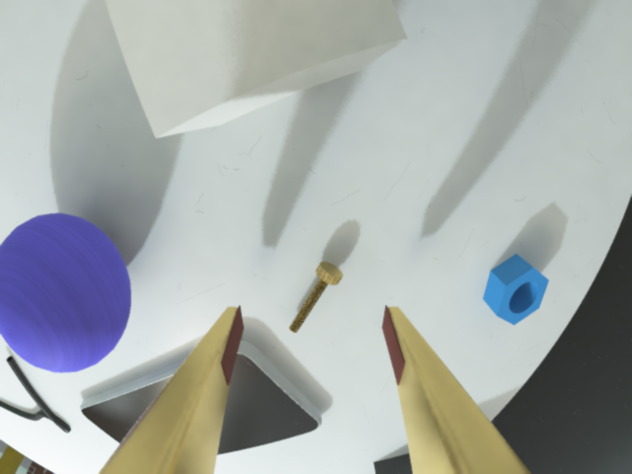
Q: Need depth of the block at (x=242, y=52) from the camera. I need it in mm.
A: 44 millimetres or so.
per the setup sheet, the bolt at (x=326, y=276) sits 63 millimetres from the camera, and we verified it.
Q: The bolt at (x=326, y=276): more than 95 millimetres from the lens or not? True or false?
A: false
